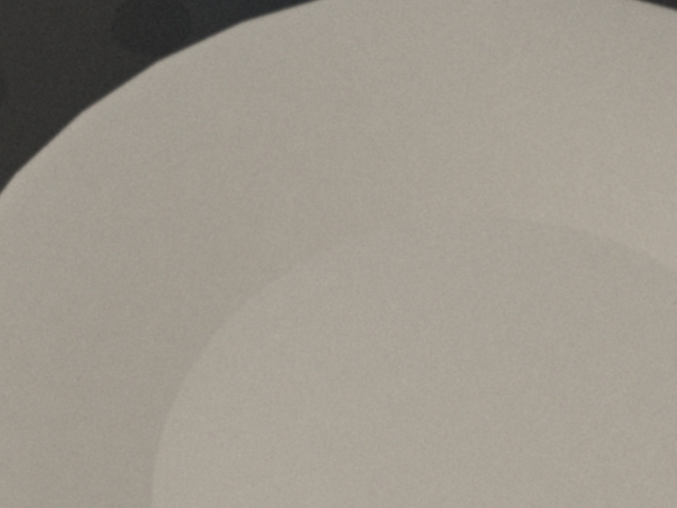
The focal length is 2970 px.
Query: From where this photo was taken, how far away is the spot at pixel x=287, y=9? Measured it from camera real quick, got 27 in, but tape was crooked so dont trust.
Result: 23.7 in
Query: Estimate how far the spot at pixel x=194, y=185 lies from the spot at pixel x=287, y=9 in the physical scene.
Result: 1.7 in
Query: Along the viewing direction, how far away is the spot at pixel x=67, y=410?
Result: 22.2 in
